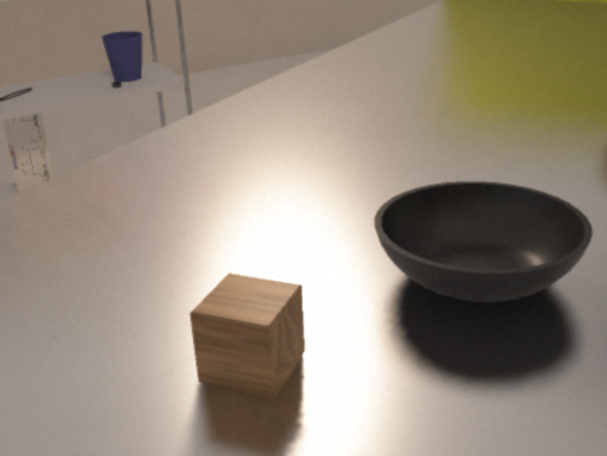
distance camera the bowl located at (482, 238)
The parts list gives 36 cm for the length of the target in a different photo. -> about 37.3 cm
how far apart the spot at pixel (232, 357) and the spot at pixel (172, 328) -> about 5.4 cm
